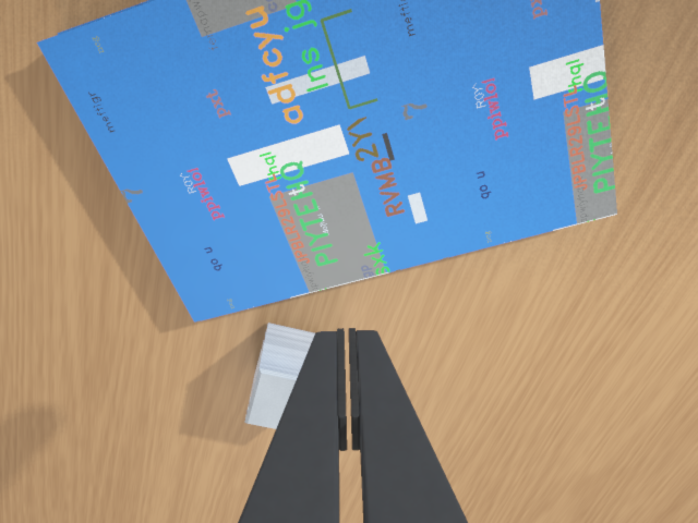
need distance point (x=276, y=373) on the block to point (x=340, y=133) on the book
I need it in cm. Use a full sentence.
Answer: A straight line from point (x=276, y=373) on the block to point (x=340, y=133) on the book would be 10.7 centimeters long.
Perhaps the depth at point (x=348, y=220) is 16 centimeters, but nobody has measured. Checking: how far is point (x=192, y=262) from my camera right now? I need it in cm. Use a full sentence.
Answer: Measured from the camera, point (x=192, y=262) is 24.4 centimeters away.
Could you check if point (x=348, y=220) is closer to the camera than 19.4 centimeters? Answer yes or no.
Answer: no
